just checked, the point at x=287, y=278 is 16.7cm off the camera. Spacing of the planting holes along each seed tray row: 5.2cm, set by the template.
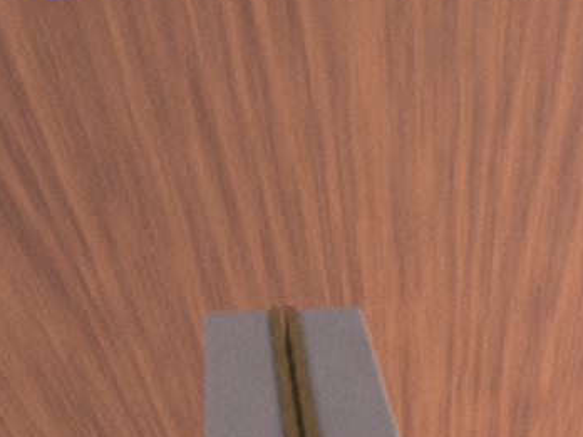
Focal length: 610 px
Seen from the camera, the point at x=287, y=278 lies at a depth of 16.7cm.
